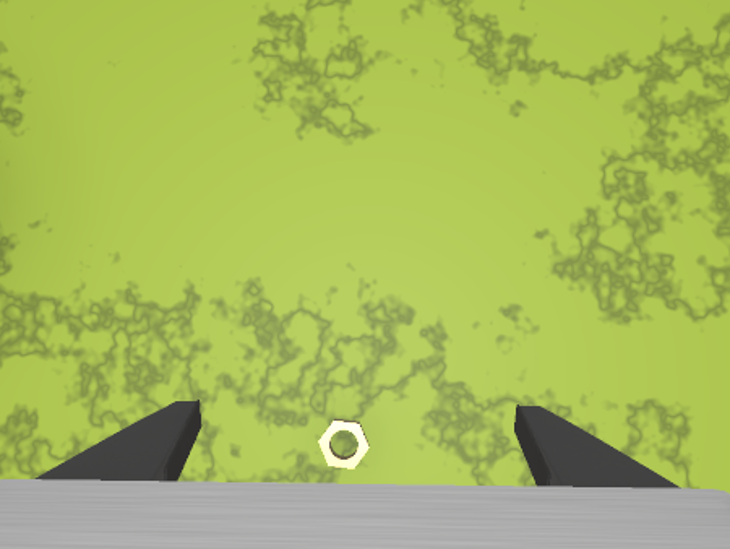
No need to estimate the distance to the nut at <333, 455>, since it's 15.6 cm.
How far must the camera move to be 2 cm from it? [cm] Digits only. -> 13.6
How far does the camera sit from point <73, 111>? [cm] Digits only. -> 17.4
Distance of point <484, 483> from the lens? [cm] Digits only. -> 16
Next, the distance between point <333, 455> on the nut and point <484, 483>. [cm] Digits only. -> 3.9
